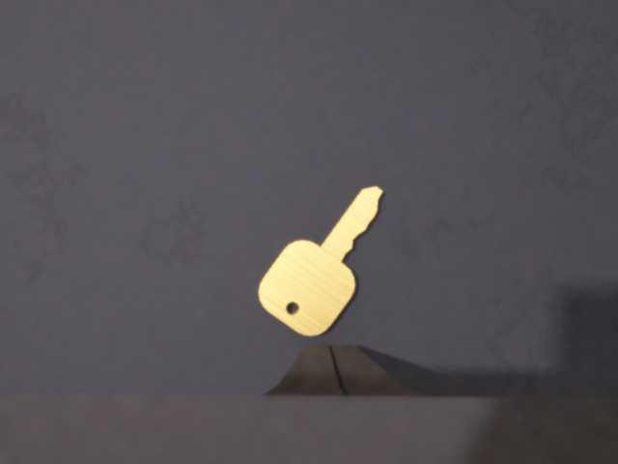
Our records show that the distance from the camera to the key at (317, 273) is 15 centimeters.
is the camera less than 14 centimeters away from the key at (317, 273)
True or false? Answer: false
